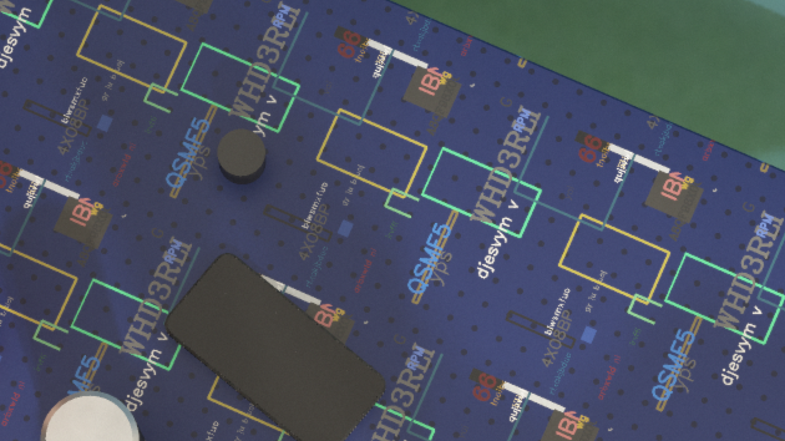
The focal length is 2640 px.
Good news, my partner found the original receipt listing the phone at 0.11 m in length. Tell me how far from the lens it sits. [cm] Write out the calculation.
True size ≈ 11.0 cm (given)
Endpoints: (192, 287), (358, 423)
Size in the image = √((358 - 192)² + (423 - 287)²) = 215 px
Distance from the camera = focal length · true size / size in the image = 2640 · 11.0 / 215 = 135.1 cm
